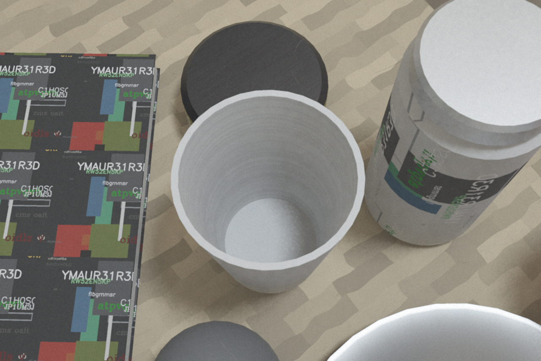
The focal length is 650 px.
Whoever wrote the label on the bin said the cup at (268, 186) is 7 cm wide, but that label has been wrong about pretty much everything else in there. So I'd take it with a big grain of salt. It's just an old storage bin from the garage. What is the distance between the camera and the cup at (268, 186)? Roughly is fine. 37 cm
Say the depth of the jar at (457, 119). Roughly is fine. 24 cm
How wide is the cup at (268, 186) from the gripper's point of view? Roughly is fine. 8 cm
